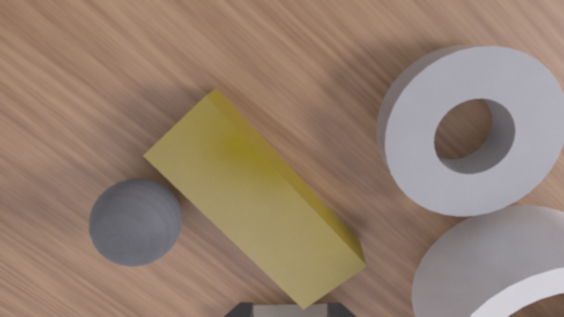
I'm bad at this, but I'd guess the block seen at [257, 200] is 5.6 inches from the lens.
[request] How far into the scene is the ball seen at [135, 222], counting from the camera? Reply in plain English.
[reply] Measured from the camera, the ball seen at [135, 222] is 5.9 inches away.
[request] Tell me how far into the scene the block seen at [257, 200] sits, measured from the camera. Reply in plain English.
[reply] The range from the camera to the block seen at [257, 200] is 6.4 inches.
